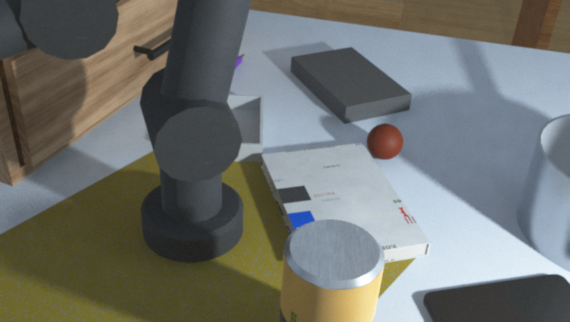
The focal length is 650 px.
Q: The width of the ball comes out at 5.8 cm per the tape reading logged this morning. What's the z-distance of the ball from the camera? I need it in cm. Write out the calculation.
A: True span = 5.8 cm (as stated)
Opposite edges: (366, 141), (402, 141)
Span in the image = 402 − 366 = 36 px
Distance = focal length × true span / span in the image = 650 × 5.8 / 36 = 104.7 cm
